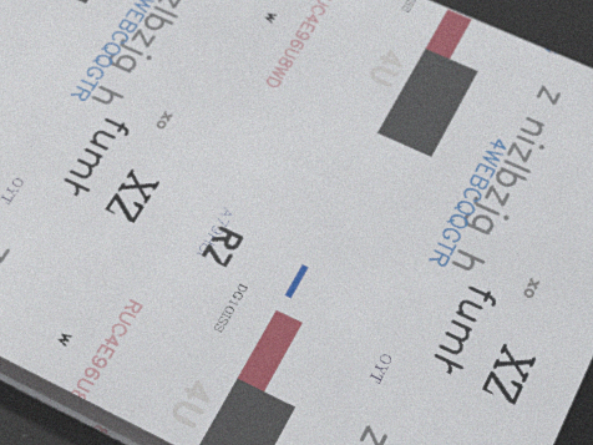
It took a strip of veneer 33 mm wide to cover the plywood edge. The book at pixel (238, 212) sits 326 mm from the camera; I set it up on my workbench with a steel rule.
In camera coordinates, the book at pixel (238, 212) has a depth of 326 mm.
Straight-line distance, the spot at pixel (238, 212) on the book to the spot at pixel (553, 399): 95 mm.
